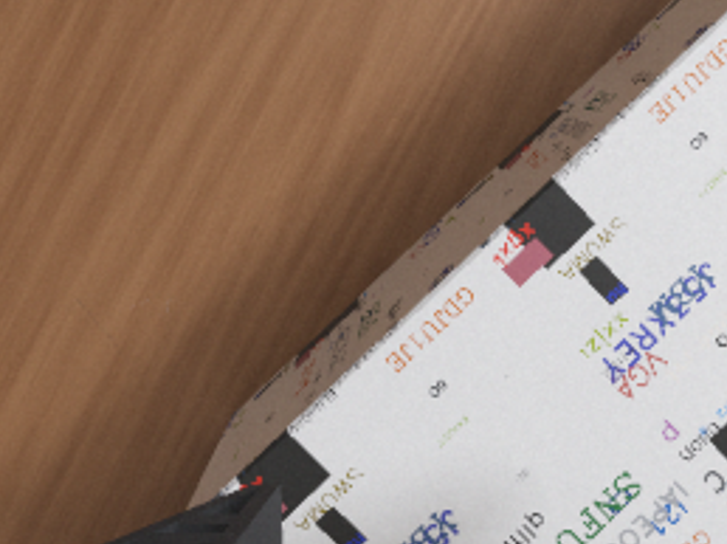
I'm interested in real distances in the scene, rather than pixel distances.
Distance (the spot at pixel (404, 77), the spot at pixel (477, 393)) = 8 cm
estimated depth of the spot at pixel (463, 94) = 22 cm
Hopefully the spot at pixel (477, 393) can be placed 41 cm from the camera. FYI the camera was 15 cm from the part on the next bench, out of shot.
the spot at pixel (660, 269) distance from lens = 17 cm
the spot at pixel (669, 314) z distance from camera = 17 cm
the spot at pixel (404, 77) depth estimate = 22 cm
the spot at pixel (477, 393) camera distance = 17 cm
